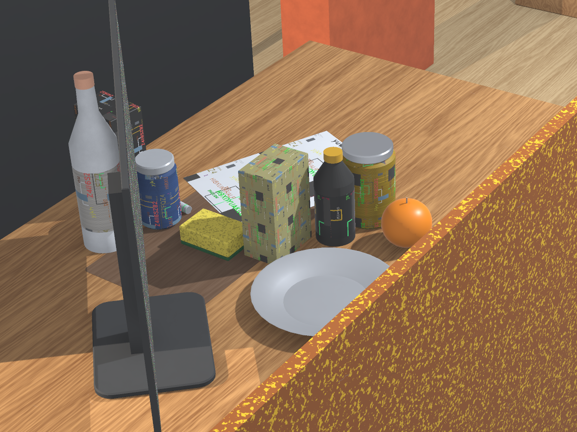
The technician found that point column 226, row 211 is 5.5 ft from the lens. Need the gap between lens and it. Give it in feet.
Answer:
5.5 ft
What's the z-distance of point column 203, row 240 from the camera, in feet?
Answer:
around 5.2 ft
